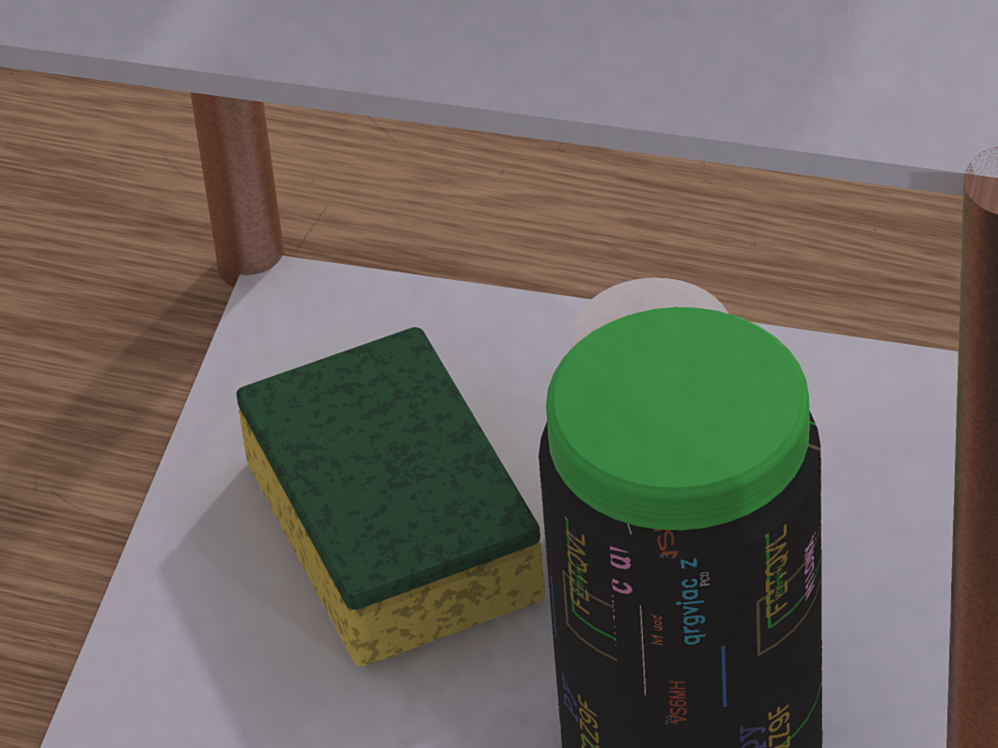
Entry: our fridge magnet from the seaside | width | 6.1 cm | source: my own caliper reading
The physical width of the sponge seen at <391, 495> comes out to 6.1 cm.
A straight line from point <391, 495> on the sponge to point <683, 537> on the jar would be 16 cm long.
